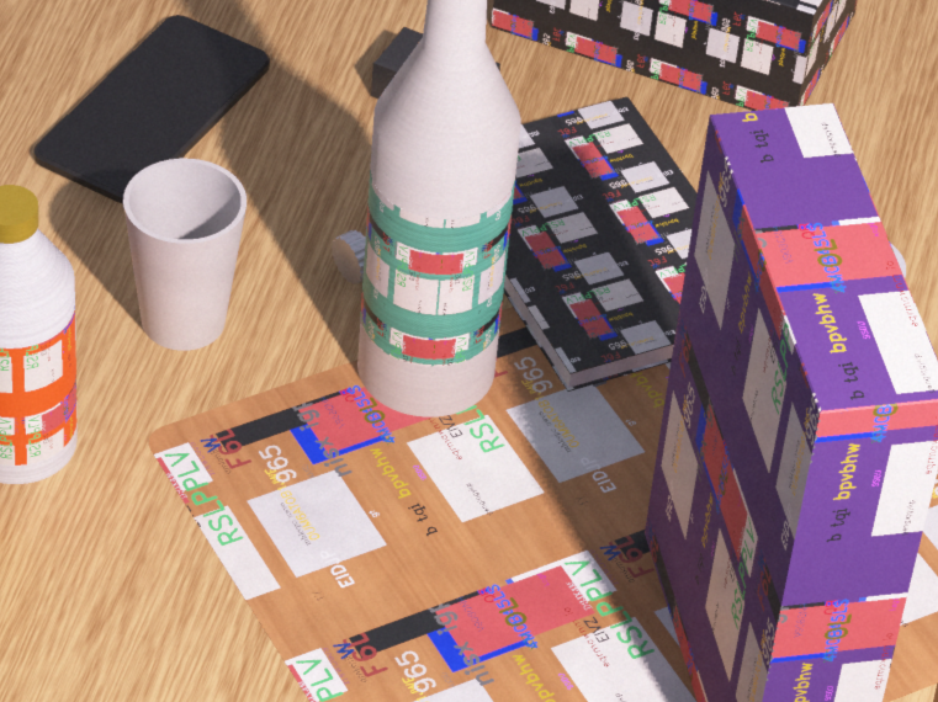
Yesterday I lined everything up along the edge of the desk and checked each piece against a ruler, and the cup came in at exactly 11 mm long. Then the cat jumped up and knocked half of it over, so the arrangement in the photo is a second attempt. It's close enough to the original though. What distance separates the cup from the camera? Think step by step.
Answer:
11 mm can't be right, so I'll go by the picture.
Real size ≈ 10.6 cm
Edge pixels: (184, 159), (184, 350)
Size in the image = 350 - 159 = 191 px
Focal length ≈ 3580 px
Depth = focal length × real size / size in the image = 3580 × 10.6 / 191 = 198.7 cm
